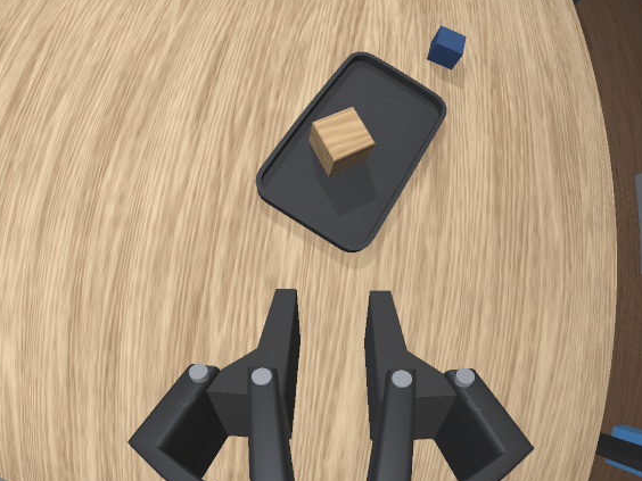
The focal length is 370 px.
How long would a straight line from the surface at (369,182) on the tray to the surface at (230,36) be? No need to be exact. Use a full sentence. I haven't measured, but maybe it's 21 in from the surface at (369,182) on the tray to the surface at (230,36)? A straight line from the surface at (369,182) on the tray to the surface at (230,36) would be 9 in long.
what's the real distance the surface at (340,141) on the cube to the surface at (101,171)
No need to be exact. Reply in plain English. Straight-line distance, the surface at (340,141) on the cube to the surface at (101,171): 9 in.
